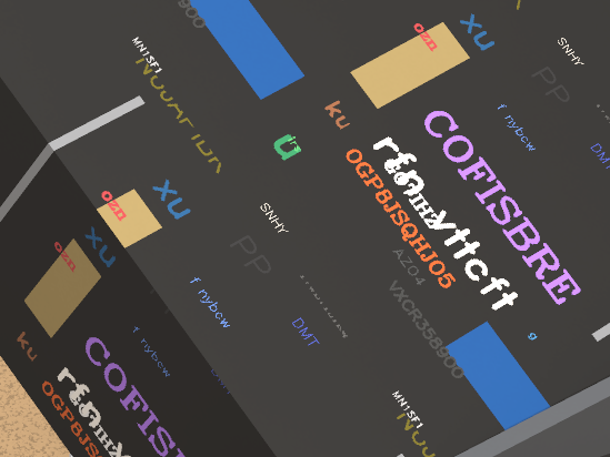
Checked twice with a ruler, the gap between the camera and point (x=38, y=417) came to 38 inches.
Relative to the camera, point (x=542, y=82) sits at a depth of 32.7 inches.
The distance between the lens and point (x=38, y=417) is 38 inches.
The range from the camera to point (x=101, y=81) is 30.9 inches.
